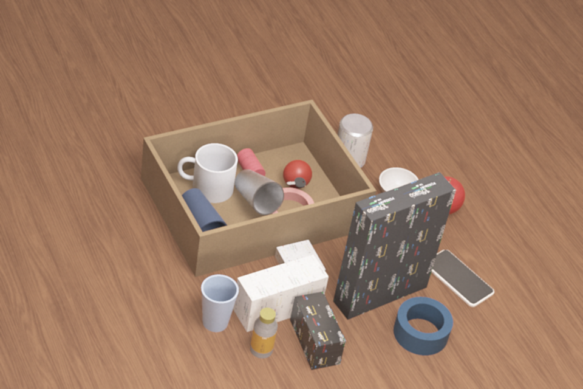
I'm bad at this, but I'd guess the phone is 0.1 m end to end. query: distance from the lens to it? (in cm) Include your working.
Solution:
True size ~ 13.8 cm
Edge pixels: (436, 257), (484, 300)
Size in pixels = sqrt((484 - 436)**2 + (300 - 257)**2) = 64 px
Focal length ~ 1360 px
Distance = focal length * true size / size in pixels = 1360 * 13.8 / 64 = 293.2 cm
